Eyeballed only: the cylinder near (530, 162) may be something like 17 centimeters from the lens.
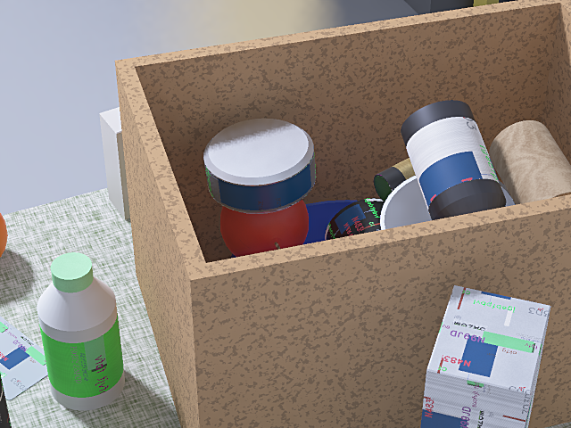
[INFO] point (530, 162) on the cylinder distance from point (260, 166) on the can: 19.9 centimeters.
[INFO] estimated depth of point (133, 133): 91.5 centimeters.
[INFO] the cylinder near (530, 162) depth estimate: 89.1 centimeters.
